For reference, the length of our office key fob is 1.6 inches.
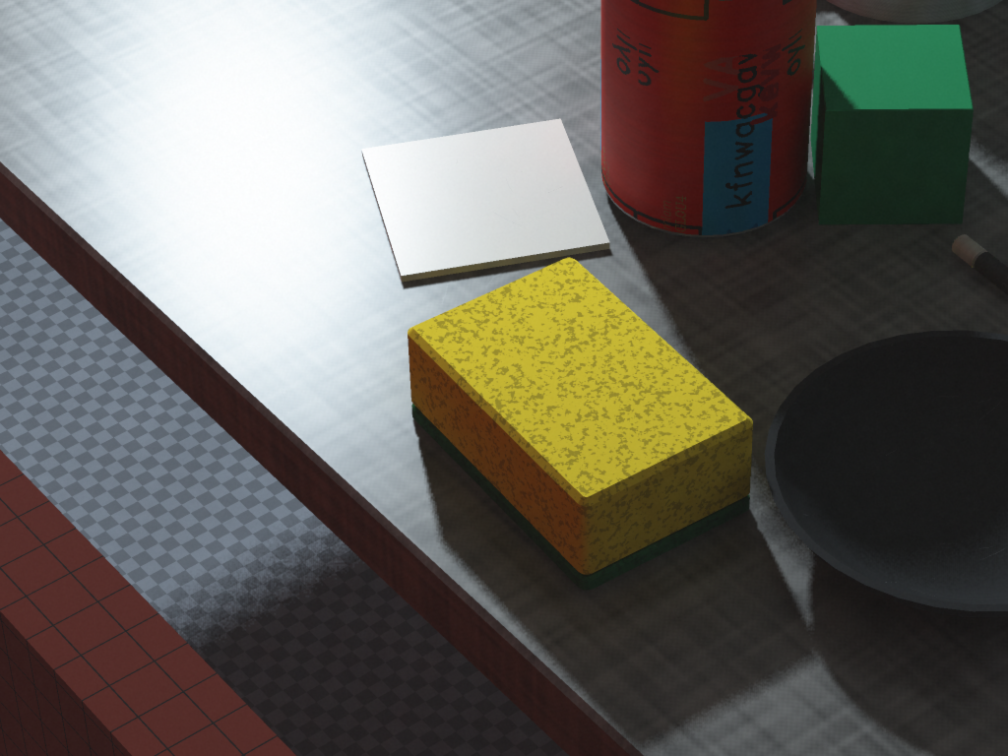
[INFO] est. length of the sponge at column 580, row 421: 4.3 inches
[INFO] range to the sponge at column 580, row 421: 37.4 inches
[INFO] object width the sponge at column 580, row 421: 3 inches
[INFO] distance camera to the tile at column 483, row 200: 43 inches
